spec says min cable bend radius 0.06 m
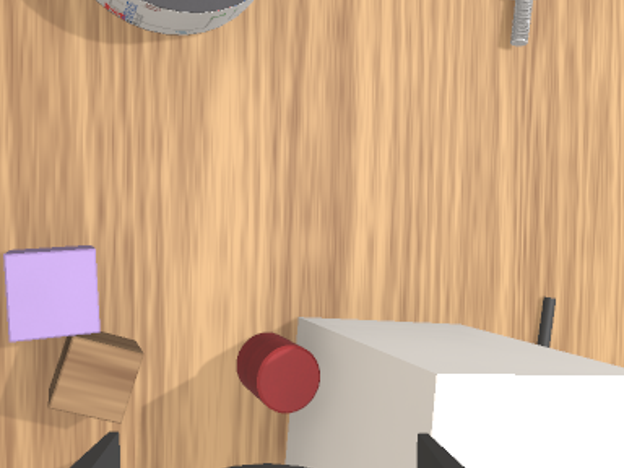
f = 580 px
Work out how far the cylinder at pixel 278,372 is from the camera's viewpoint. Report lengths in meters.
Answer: about 0.216 m
